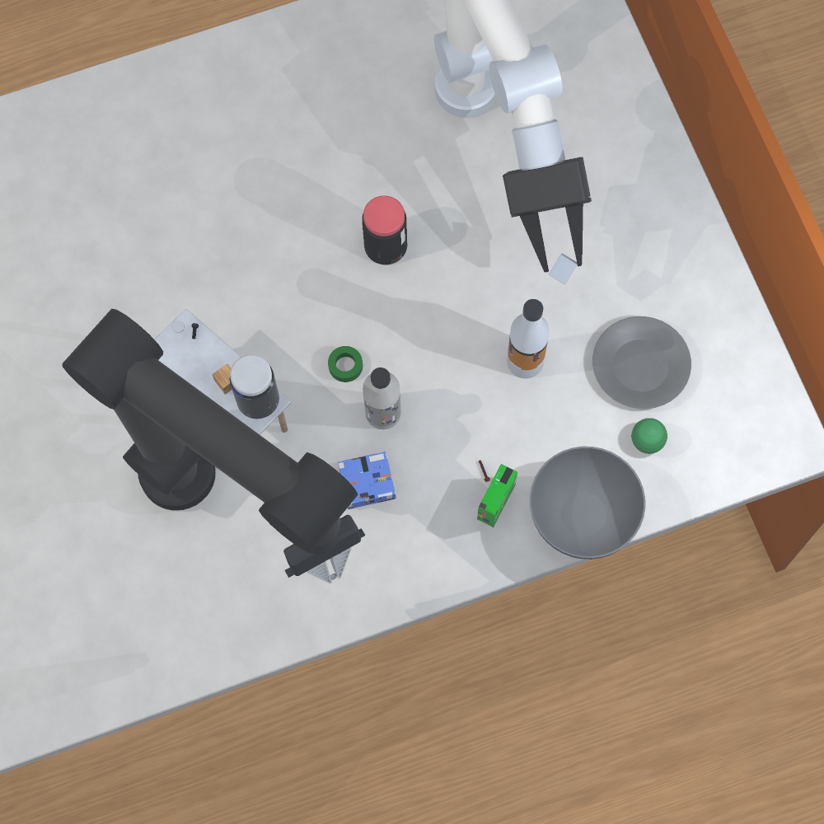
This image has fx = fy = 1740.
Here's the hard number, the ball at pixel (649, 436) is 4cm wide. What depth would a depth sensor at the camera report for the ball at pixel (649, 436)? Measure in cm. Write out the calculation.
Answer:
Physical size ≈ 4.0 cm (given)
Edges: (636, 423), (662, 448)
Apparent size = √((662 − 636)² + (448 − 423)²) = 36 px
Distance = focal length × physical size / apparent size = 1740 × 4.0 / 36 = 193.3 cm
